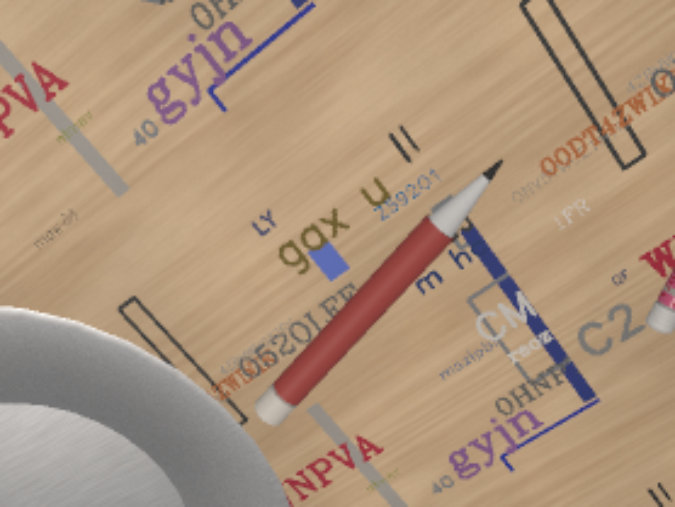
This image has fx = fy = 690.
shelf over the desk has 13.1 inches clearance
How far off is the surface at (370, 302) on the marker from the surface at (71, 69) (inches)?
4.4 inches
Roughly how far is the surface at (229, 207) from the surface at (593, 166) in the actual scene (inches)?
4.4 inches
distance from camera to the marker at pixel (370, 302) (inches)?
8.3 inches
